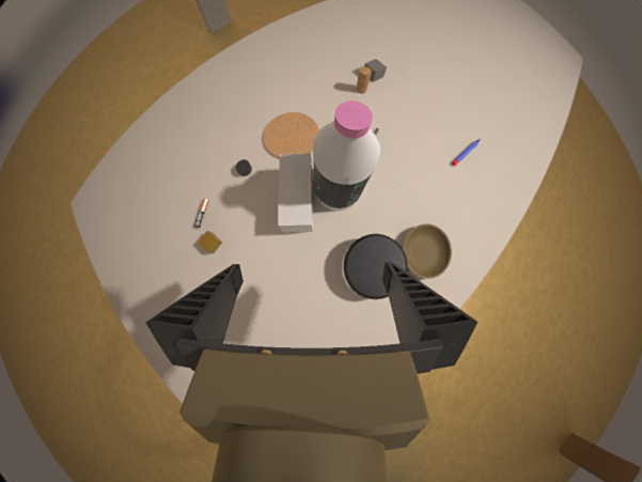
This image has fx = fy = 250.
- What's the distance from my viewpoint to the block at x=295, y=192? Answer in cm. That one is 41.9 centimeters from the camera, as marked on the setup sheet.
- That's 41.9 centimeters.
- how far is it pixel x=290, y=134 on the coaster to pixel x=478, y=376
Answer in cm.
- 221.5 centimeters
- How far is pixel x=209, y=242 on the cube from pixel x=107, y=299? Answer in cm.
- Straight line: 217.2 centimeters.
